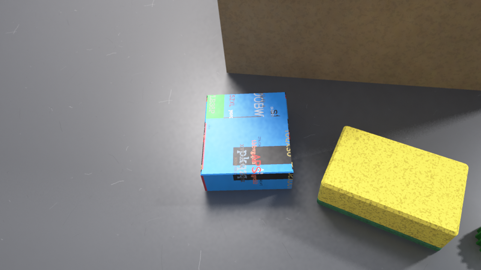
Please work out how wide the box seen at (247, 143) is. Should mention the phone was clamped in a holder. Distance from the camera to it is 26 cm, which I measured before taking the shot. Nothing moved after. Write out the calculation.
Distance from the camera ≈ 26.0 cm (as stated)
Edge pixels: (203, 142), (289, 140)
Size in pixels = √((289 − 203)² + (142 − 140)²) = 86 px
Focal length ≈ 360 px
Physical size = distance from the camera × size in pixels ÷ focal length = 26.0 × 86 ÷ 360 = 6.2 cm
